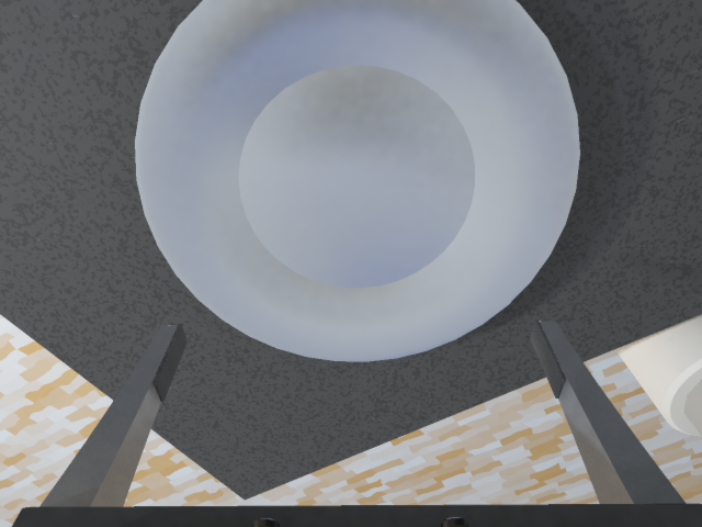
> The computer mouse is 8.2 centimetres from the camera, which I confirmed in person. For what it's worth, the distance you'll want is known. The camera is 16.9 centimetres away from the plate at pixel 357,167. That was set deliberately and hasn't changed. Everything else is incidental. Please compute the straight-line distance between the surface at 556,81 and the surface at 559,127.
1.5 centimetres
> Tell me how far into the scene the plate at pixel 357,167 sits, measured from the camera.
16.9 centimetres
